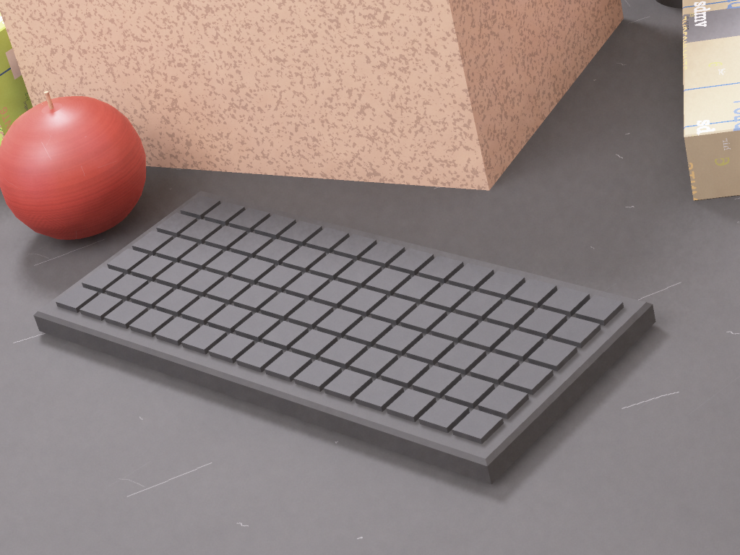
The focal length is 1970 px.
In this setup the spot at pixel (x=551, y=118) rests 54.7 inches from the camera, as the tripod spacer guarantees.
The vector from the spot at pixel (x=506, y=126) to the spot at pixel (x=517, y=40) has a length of 2.3 inches.
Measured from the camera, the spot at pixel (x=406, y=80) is 51.3 inches away.
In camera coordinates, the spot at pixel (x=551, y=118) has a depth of 54.7 inches.
